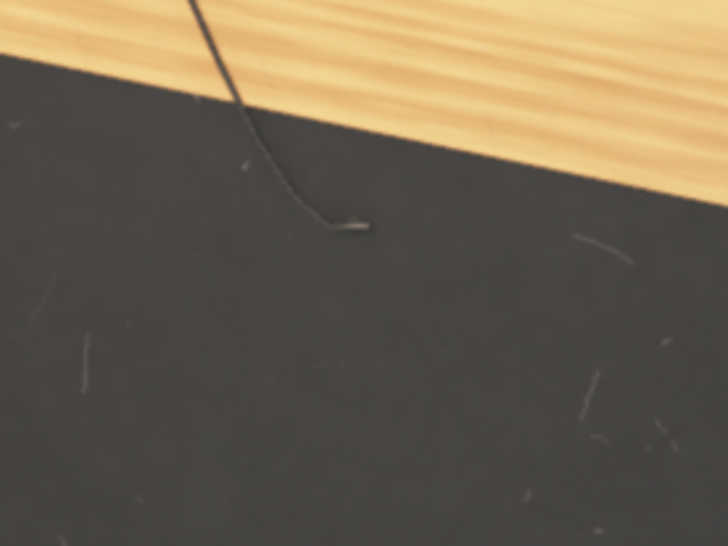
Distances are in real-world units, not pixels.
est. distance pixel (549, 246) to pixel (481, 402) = 8.8 centimeters.
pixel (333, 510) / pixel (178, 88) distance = 22.9 centimeters.
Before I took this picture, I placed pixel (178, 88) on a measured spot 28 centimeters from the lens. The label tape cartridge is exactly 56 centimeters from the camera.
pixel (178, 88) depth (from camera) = 28 centimeters.
